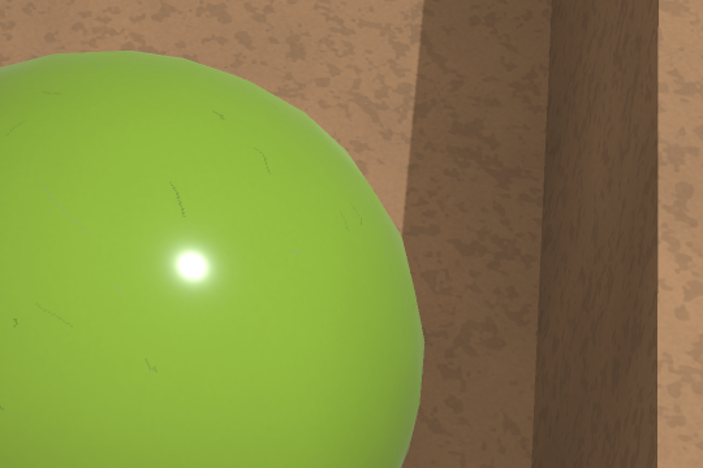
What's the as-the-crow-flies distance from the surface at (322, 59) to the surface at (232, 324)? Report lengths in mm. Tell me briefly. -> Just about 138 mm.
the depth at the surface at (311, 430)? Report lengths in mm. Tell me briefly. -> Approximately 291 mm.
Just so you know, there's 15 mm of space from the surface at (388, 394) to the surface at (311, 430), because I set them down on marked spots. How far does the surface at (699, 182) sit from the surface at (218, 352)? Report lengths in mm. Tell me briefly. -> Straight line: 71 mm.
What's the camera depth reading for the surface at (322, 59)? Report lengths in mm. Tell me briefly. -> Depth: 419 mm.
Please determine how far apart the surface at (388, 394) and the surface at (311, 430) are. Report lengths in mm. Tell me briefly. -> 15 mm
